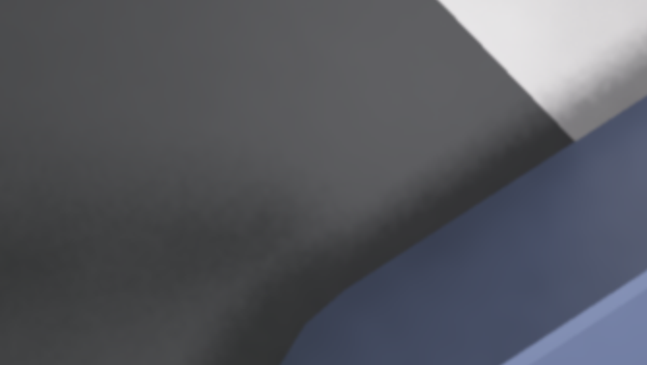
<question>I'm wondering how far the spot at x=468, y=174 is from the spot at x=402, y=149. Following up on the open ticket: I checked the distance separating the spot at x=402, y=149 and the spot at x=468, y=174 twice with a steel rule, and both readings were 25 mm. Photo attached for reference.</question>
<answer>25 mm.</answer>
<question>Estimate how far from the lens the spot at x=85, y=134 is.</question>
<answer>234 mm.</answer>
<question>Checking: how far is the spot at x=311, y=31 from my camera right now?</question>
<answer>233 mm.</answer>
